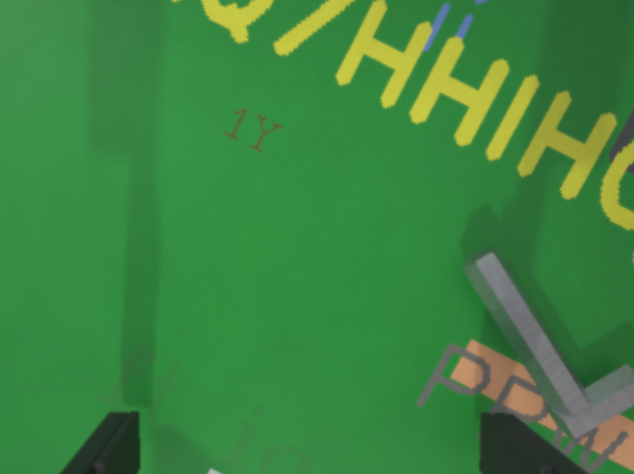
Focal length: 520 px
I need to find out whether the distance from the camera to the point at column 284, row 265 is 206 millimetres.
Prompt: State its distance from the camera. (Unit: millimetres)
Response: 124 millimetres.

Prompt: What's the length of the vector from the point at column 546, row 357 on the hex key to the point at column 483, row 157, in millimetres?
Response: 47 millimetres.

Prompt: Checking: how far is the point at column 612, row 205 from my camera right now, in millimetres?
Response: 130 millimetres.

